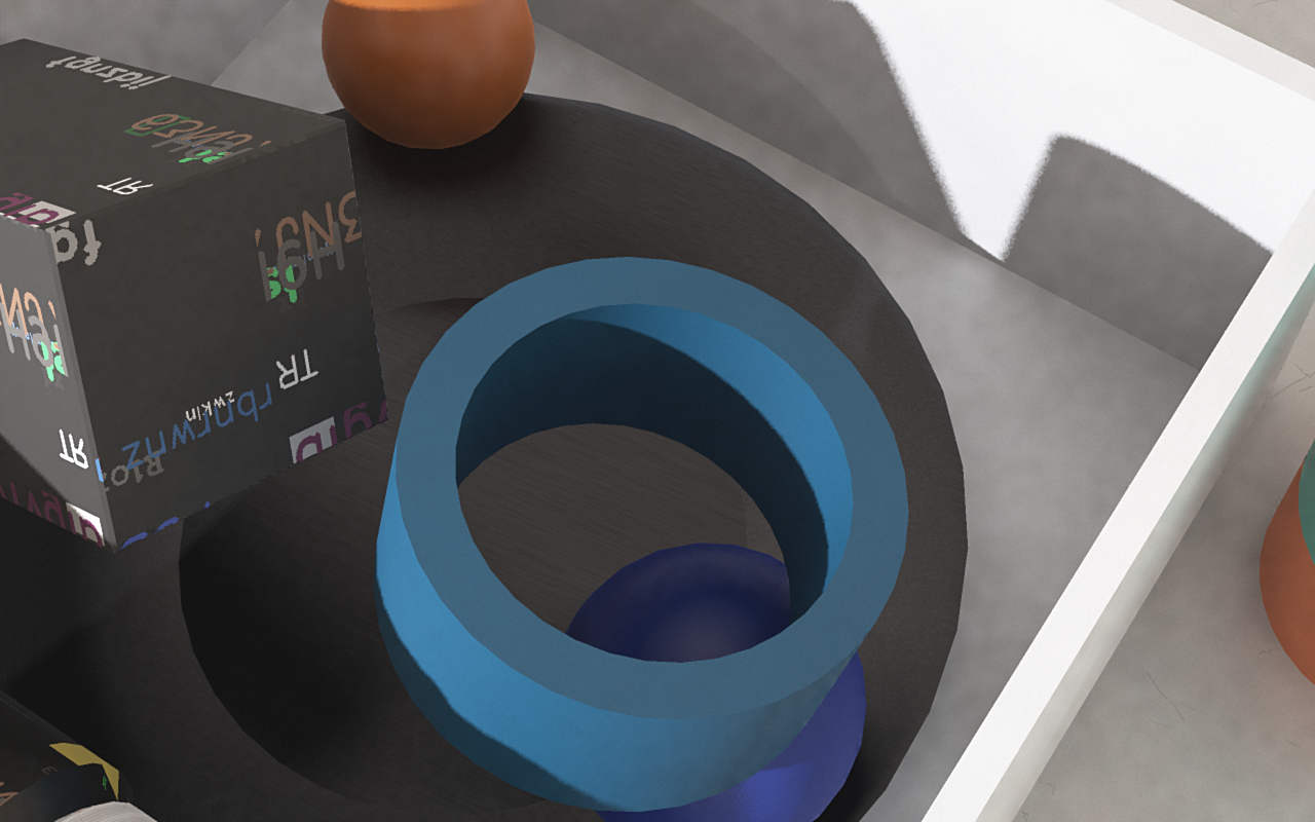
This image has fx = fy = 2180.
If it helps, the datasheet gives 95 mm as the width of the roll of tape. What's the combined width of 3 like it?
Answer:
285 mm
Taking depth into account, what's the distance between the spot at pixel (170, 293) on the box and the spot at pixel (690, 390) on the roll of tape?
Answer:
approximately 108 mm
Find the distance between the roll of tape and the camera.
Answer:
approximately 451 mm
